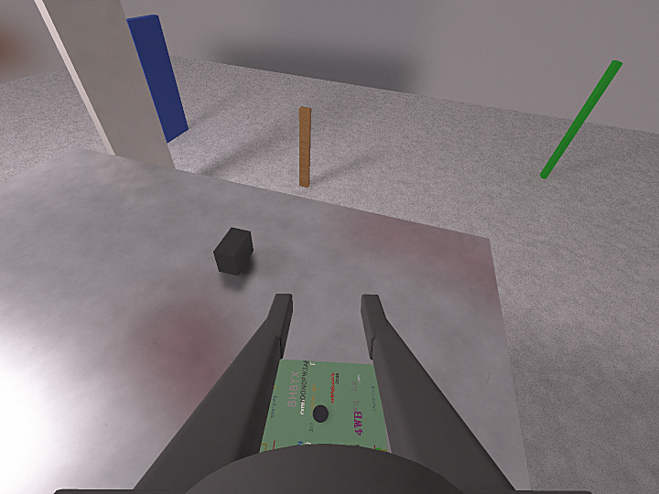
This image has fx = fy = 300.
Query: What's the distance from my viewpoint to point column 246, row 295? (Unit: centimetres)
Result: 48.8
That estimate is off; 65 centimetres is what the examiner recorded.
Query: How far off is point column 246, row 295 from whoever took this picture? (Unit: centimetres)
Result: 65
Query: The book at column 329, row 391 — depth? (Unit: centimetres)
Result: 49.5
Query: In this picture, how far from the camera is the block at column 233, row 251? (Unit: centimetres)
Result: 65.3
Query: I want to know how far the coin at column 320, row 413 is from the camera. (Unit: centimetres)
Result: 46.7
